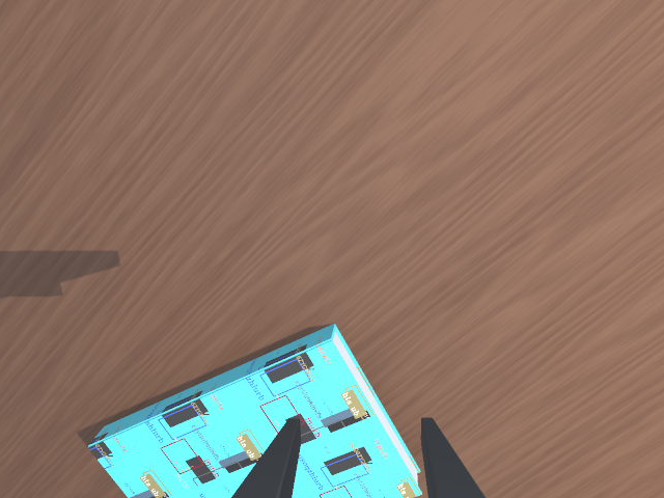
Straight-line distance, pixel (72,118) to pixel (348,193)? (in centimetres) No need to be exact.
around 15 cm
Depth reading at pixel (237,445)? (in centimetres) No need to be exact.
around 30 cm
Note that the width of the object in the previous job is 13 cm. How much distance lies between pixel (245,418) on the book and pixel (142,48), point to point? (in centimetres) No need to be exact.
around 21 cm
